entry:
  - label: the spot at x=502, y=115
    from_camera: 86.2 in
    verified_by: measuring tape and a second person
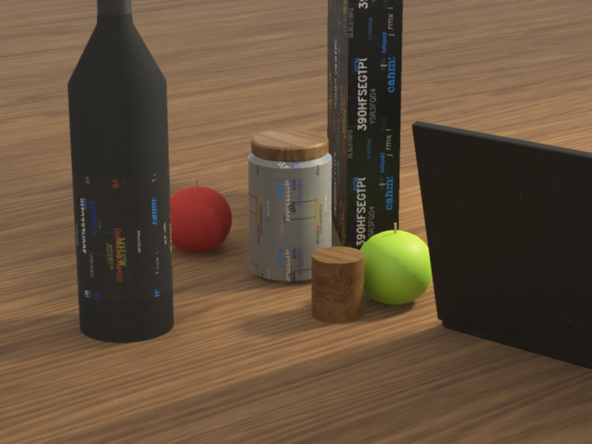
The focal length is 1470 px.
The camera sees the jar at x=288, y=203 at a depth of 57.4 in.
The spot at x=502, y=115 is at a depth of 86.2 in.
